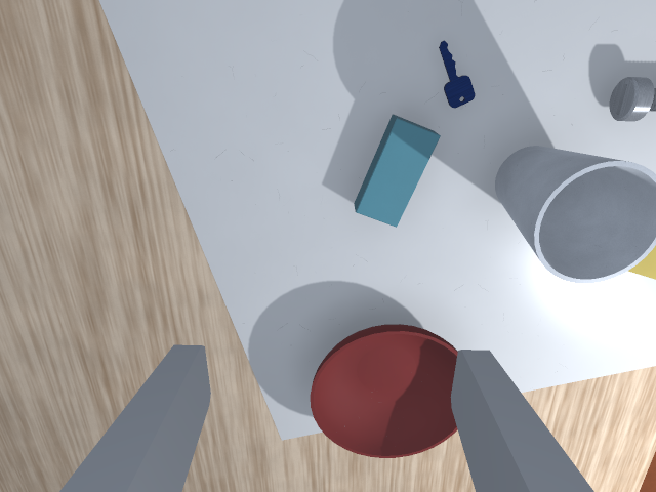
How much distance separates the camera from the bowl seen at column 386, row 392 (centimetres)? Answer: 44.4 centimetres.
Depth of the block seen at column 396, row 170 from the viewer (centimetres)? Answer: 33.2 centimetres.
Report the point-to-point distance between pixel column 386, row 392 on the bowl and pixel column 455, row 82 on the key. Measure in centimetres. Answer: 29.6 centimetres.
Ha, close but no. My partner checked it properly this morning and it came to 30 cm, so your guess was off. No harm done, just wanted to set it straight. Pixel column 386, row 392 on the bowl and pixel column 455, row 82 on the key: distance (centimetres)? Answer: 30 centimetres.
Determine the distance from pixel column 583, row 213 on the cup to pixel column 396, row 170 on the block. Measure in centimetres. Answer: 14.5 centimetres.
